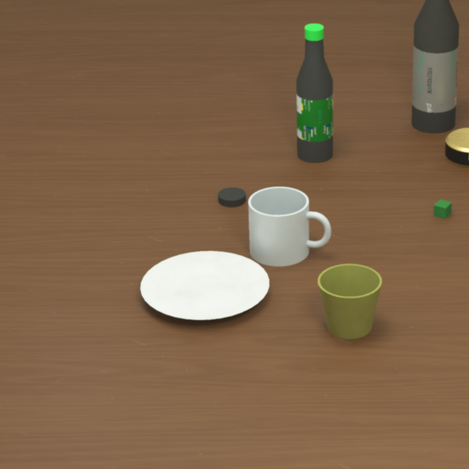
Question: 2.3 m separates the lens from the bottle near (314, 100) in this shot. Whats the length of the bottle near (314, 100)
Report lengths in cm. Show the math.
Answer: Depth = 230.0 cm (given)
Edges: (314, 24), (314, 162)
Apparent size = 162 - 24 = 138 px
Focal length: about 1650 px
Real size = depth * apparent size / focal length = 230.0 * 138 / 1650 = 19.2 cm
